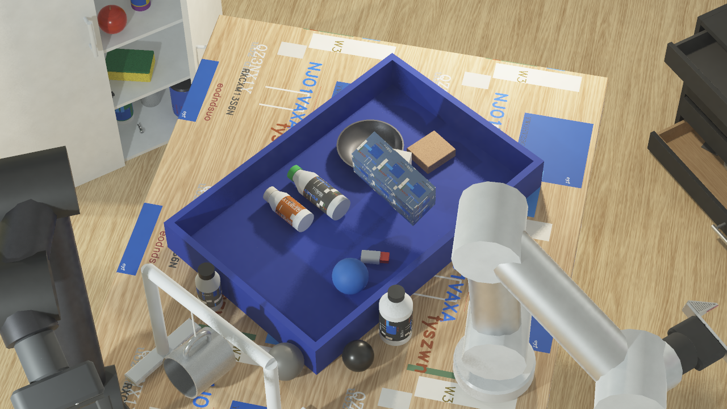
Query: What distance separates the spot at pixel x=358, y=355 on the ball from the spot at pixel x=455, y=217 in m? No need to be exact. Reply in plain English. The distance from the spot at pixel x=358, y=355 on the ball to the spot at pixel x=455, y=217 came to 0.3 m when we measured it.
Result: Measured in 3D, the distance from the spot at pixel x=358, y=355 on the ball to the spot at pixel x=455, y=217 is 0.3 m.
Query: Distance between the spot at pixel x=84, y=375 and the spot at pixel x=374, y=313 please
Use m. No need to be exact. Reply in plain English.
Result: The direct distance between the spot at pixel x=84, y=375 and the spot at pixel x=374, y=313 works out to 0.5 m.
